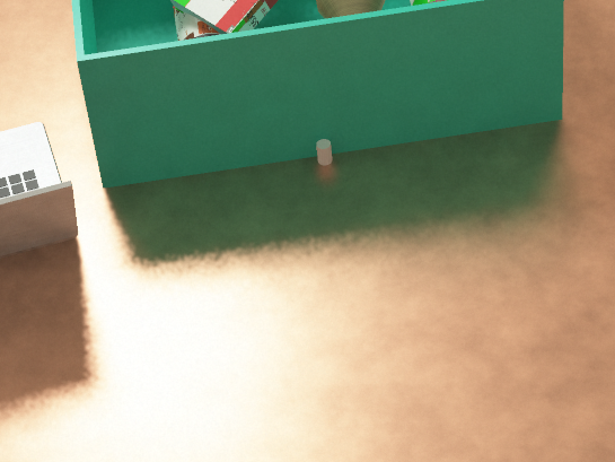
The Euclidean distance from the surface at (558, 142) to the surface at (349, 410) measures 0.5m.
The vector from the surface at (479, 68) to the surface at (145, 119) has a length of 0.4m.
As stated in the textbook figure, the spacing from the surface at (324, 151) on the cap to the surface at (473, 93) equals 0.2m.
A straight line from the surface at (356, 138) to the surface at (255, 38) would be 0.2m long.
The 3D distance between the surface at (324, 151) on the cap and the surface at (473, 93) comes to 0.2m.
